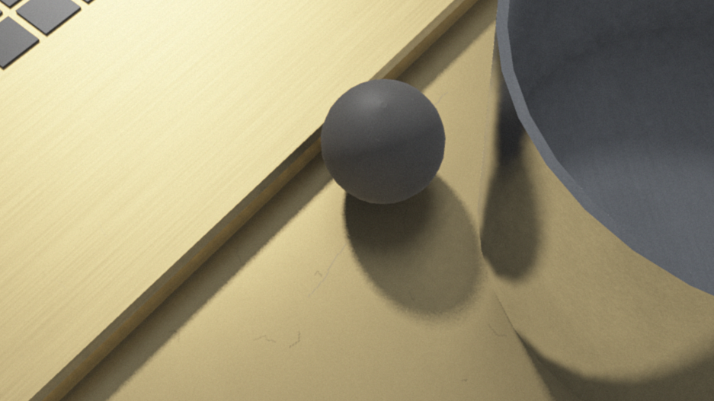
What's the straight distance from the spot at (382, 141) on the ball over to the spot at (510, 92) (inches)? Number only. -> 2.8
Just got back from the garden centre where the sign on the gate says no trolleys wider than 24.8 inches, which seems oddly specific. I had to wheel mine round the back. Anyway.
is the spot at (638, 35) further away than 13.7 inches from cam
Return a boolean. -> true
